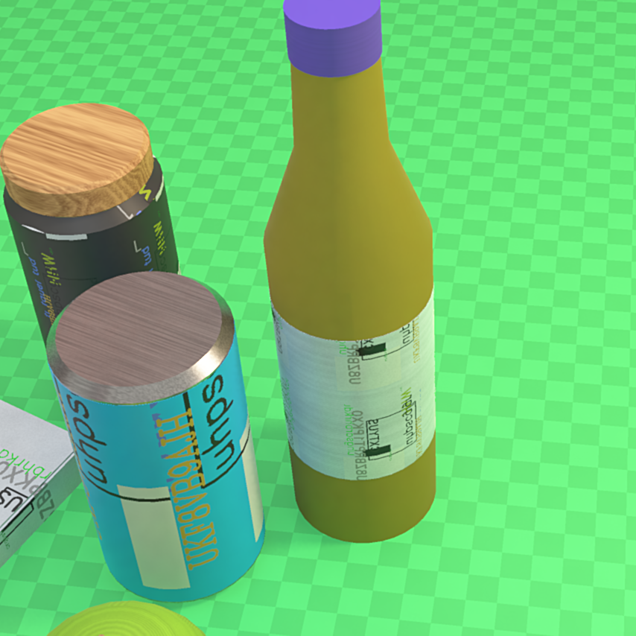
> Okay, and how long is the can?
~132 millimetres
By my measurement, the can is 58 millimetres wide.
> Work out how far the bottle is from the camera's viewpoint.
~425 millimetres
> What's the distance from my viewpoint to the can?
~431 millimetres
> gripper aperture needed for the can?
58 millimetres
